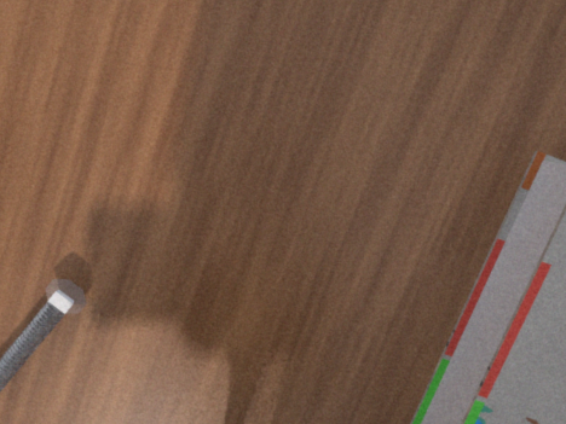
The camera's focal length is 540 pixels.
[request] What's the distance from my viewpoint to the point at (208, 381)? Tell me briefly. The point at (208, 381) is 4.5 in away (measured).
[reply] The answer is 4.5 in.
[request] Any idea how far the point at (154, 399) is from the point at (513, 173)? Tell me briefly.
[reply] It comes to 3.4 in.
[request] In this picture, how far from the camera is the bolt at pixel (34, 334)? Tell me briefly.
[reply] That's 4.1 in.
